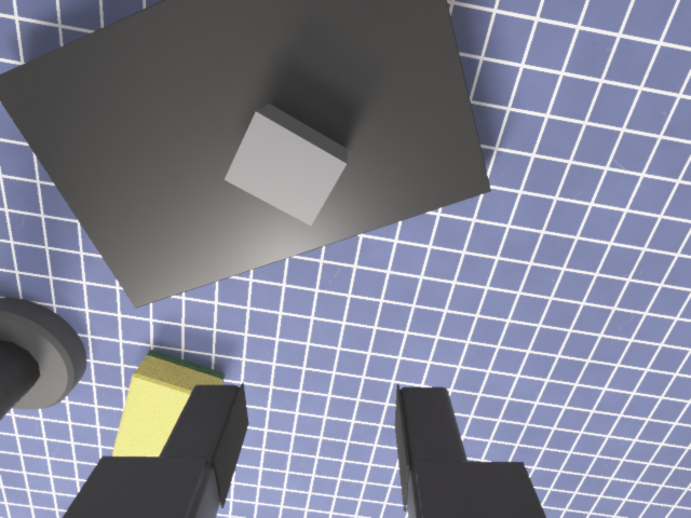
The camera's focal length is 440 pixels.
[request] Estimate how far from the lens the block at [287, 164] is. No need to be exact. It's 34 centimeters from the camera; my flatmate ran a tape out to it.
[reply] 34 centimeters.
